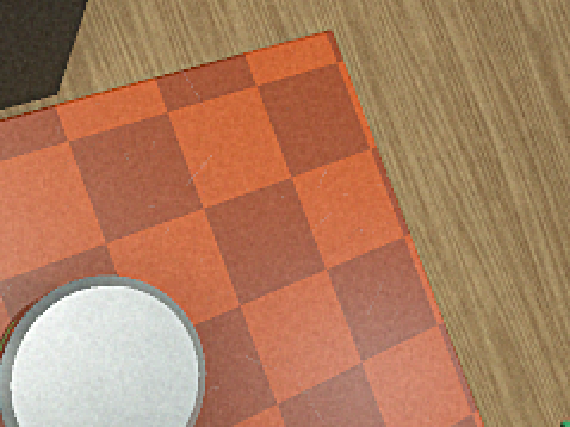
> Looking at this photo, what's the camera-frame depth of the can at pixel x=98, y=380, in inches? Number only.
9.8
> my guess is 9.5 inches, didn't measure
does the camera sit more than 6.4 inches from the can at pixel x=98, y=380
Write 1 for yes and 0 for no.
1
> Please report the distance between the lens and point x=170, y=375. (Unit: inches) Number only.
10.2
